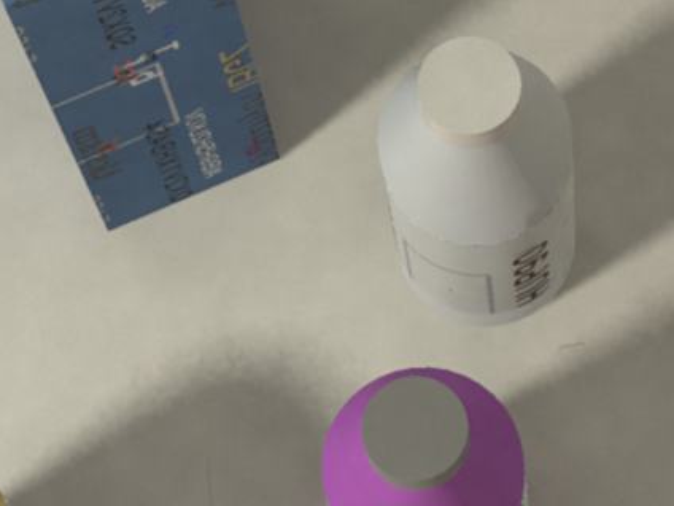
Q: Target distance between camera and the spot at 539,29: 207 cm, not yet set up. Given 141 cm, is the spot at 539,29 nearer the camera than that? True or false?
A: True.
